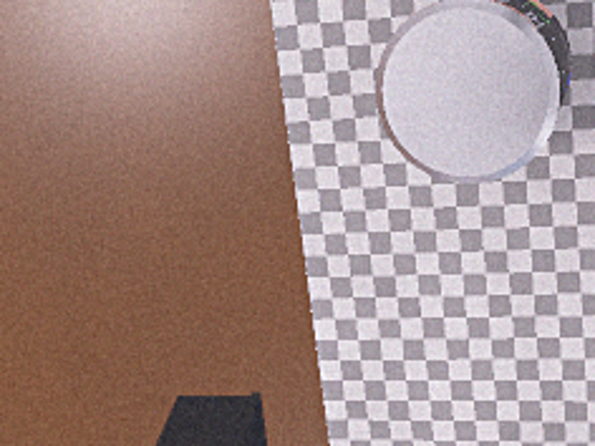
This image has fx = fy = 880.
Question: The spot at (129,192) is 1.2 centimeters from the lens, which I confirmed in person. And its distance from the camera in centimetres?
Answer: 1.2 centimeters can't be right. It looks like about 52.8 centimeters.

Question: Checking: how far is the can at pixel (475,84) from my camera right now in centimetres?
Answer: 33.3 centimeters.

